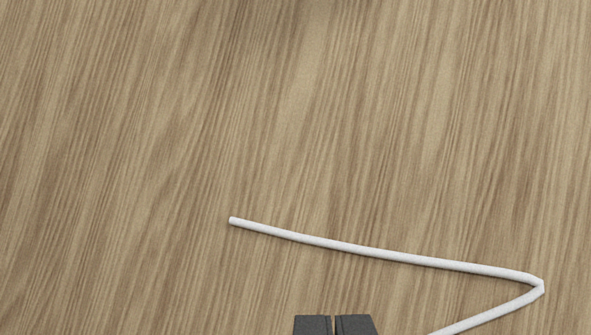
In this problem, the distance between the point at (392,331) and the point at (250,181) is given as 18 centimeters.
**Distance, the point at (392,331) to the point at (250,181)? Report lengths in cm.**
18 centimeters

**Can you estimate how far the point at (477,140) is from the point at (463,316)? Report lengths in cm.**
14.1 centimeters

